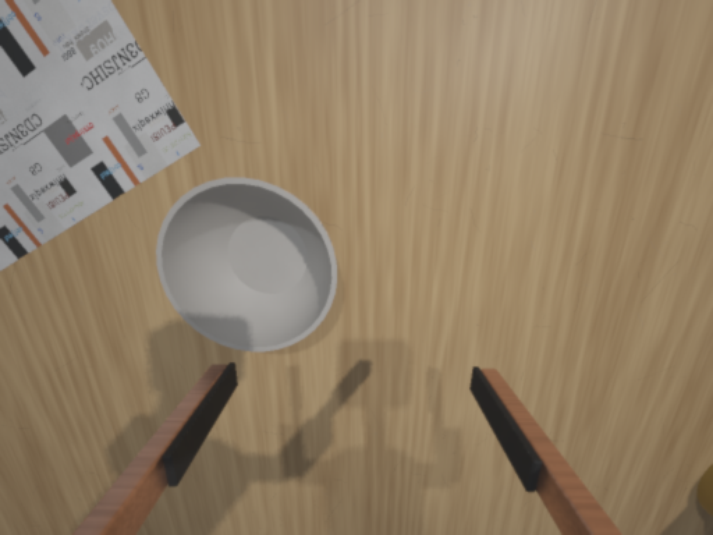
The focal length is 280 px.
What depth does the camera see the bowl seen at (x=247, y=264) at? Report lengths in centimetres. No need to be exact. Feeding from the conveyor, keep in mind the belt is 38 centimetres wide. 19
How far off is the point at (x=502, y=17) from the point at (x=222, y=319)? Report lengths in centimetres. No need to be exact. 24
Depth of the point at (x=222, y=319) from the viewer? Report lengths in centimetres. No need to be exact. 18
